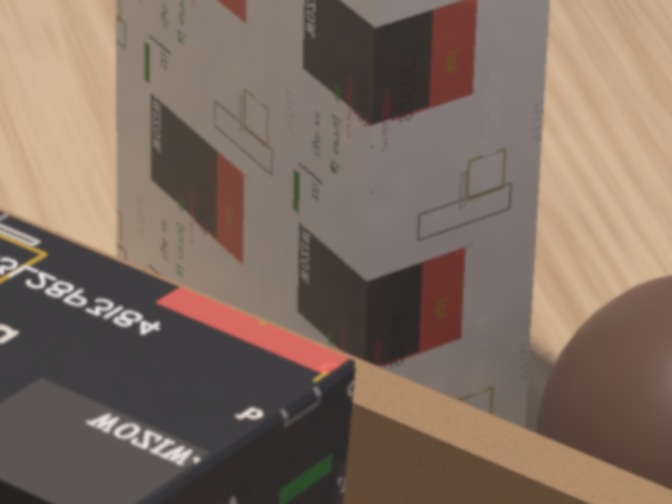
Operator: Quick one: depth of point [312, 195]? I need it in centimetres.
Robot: 79.2 centimeters
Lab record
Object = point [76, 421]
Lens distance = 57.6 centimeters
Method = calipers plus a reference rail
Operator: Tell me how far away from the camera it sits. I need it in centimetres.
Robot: 57.6 centimeters
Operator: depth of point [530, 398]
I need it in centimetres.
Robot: 90.1 centimeters
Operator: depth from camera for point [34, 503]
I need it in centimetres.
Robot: 55.9 centimeters
